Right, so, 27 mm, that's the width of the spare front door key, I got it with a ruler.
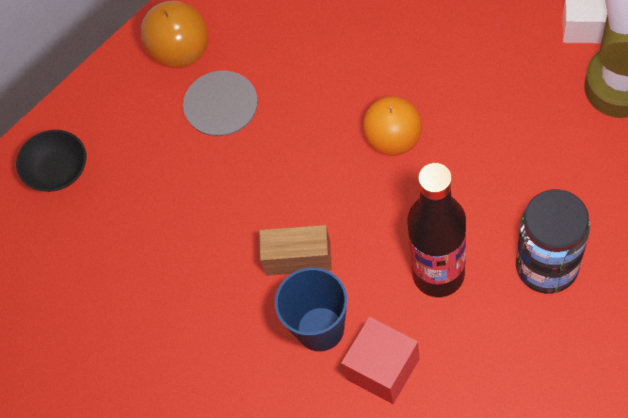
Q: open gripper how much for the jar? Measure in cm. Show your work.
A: Distance from the camera ≈ 114.4 cm
Edge pixels: (519, 236), (584, 246)
Apparent size = √((584 - 519)² + (246 - 236)²) = 66 px
Focal length ≈ 1110 px
True size = distance from the camera · apparent size / focal length = 114.4 · 66 / 1110 = 6.8 cm
